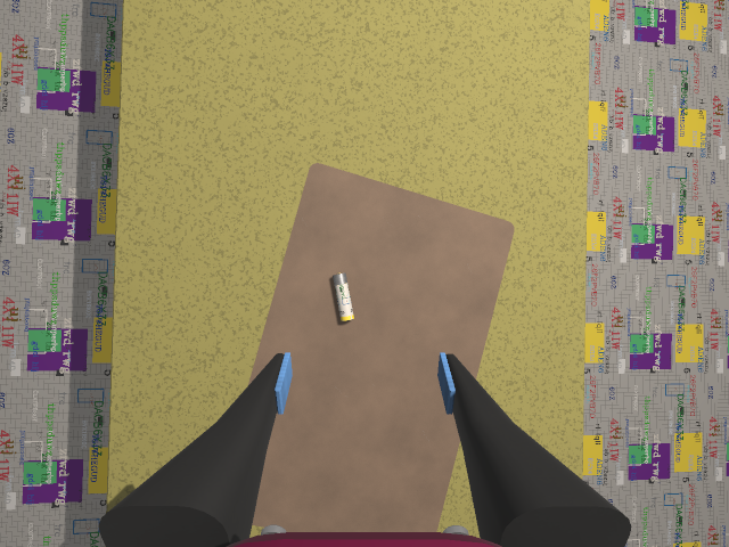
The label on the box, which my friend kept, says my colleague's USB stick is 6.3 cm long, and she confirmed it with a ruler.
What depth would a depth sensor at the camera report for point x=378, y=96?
46.5 cm
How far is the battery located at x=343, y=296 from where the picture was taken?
44.3 cm
